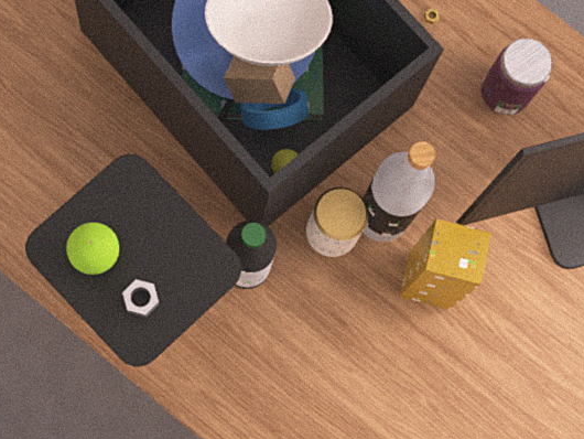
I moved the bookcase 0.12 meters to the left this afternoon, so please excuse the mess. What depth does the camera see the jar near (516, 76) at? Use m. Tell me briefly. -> In camera coordinates, the jar near (516, 76) has a depth of 1.64 meters.
